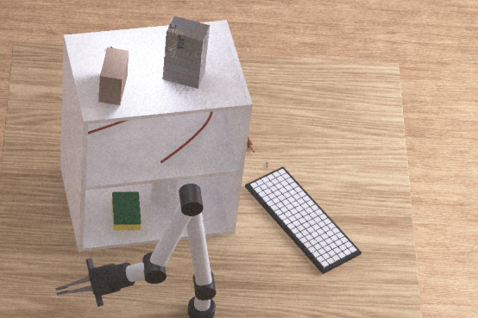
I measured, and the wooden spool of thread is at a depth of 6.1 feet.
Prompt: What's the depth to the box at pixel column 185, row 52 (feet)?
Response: The distance from the camera to the box at pixel column 185, row 52 is 15.2 feet.

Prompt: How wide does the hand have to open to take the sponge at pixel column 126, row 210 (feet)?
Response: The sponge at pixel column 126, row 210 measures 0.2 feet across.

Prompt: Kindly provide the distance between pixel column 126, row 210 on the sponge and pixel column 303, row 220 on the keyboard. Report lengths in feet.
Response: Pixel column 126, row 210 on the sponge and pixel column 303, row 220 on the keyboard are 1.6 feet apart.

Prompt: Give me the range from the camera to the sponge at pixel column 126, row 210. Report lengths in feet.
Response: The z-distance from the camera to the sponge at pixel column 126, row 210 is 16.5 feet.

